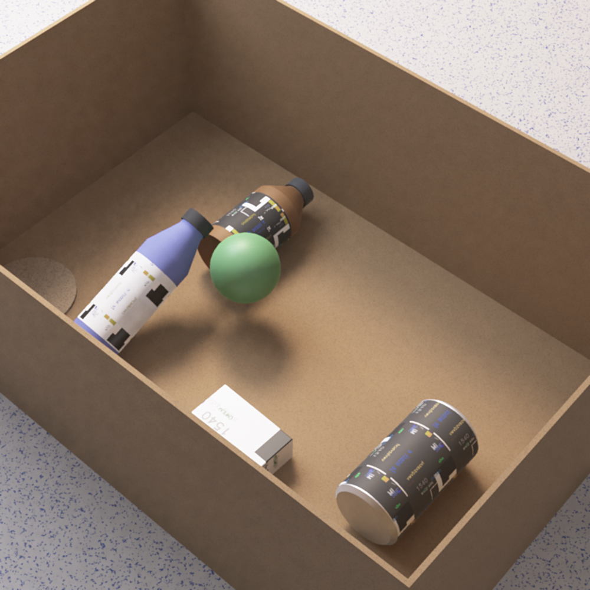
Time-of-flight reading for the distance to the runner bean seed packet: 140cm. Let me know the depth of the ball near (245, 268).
That's 111cm.
